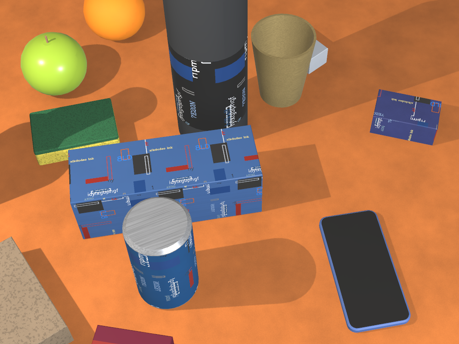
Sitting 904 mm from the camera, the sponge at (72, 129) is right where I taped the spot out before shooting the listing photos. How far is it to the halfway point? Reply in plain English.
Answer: That would be 452 mm.
